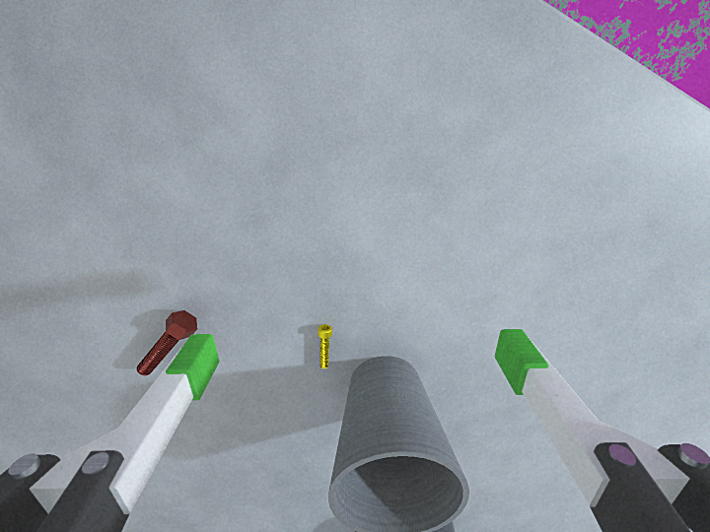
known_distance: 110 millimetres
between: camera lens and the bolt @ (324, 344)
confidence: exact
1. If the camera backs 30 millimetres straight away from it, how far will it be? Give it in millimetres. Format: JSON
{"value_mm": 140}
